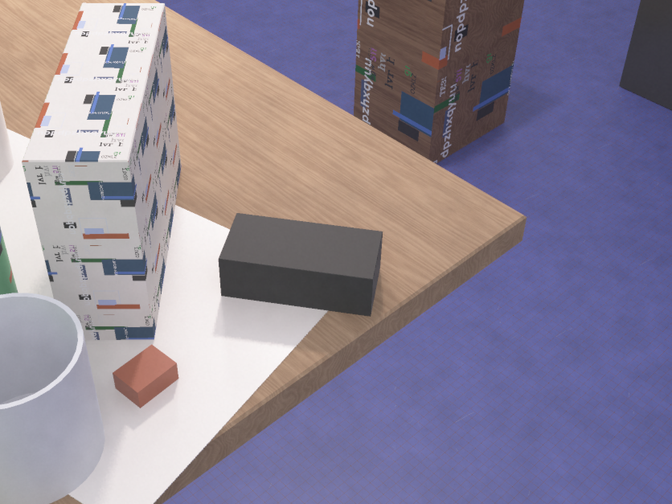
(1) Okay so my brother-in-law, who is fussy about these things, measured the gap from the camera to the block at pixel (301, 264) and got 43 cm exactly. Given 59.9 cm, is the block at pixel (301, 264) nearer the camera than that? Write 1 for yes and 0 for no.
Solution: 1
